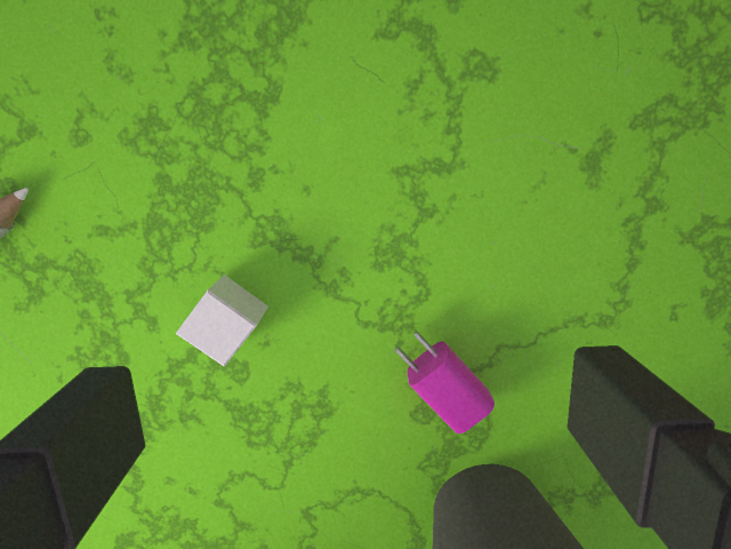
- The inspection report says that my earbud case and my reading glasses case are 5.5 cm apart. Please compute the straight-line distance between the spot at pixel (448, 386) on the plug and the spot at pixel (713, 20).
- ~20.6 cm.
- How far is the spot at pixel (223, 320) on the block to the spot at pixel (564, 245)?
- ~17.3 cm.
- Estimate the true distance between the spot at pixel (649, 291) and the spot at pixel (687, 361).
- ~4.9 cm.
